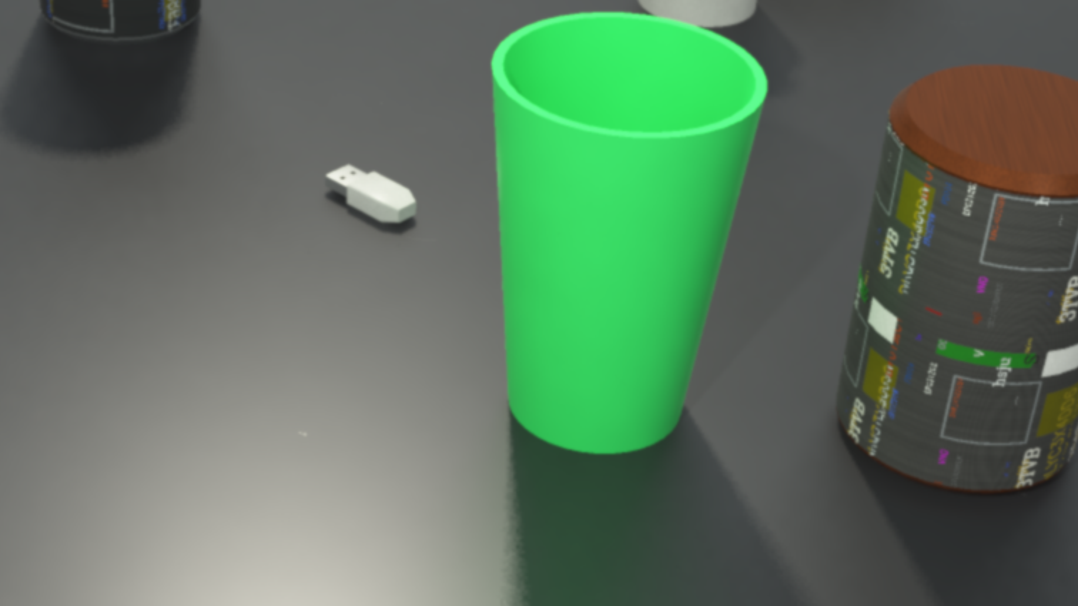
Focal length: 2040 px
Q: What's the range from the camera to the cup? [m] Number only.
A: 0.562
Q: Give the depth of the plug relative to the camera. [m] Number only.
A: 0.723
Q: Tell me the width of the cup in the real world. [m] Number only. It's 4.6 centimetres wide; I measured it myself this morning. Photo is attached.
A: 0.046
